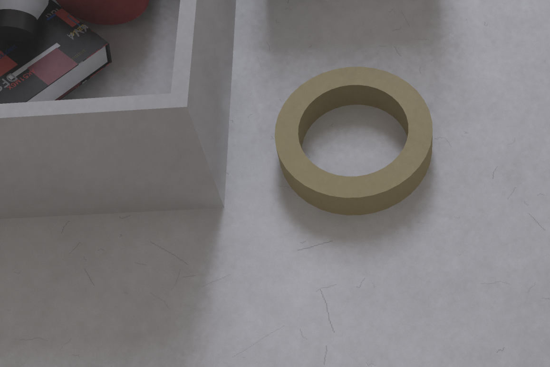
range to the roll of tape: 23 inches.
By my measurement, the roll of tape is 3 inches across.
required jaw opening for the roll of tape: 3 inches.
